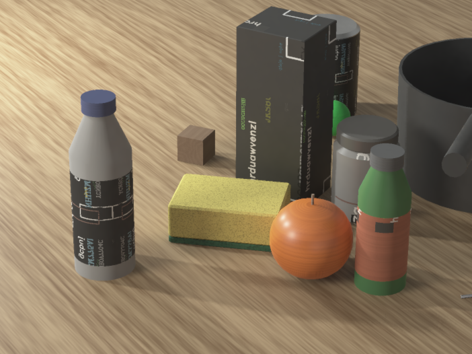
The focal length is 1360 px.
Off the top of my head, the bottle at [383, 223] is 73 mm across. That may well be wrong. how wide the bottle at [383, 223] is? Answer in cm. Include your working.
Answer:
Depth ≈ 119.9 cm
Edges: (357, 218), (409, 221)
Size in pixels = sqrt((409 - 357)^2 + (221 - 218)^2) = 52 px
Real size = depth * size in pixels / focal length = 119.9 * 52 / 1360 = 4.6 cm
